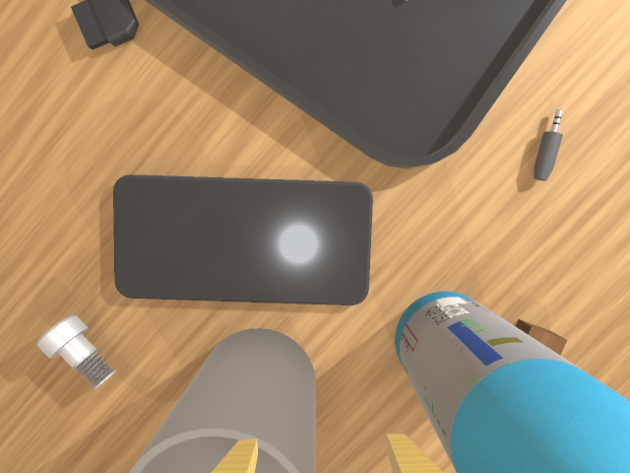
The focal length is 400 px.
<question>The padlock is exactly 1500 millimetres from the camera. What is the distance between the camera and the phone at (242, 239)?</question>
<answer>~237 millimetres</answer>
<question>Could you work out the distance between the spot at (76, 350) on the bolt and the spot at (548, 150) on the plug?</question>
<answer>~296 millimetres</answer>
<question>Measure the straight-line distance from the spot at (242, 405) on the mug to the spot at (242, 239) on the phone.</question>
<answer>~103 millimetres</answer>
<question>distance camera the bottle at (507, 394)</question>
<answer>~129 millimetres</answer>
